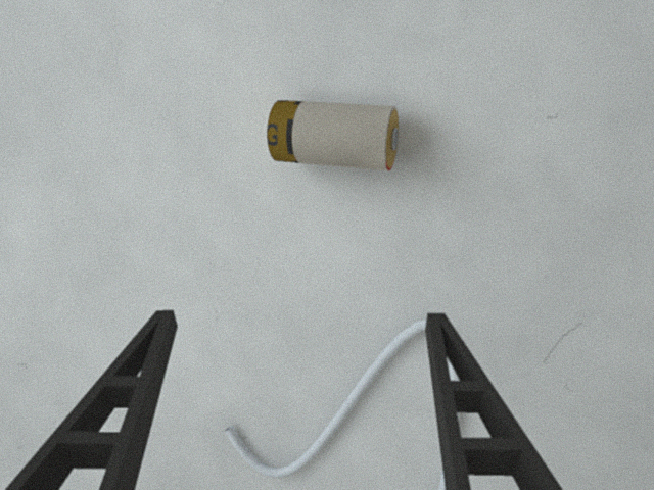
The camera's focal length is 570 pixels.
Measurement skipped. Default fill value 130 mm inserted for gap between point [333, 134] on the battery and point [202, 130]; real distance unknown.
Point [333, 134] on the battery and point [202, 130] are 77 mm apart.
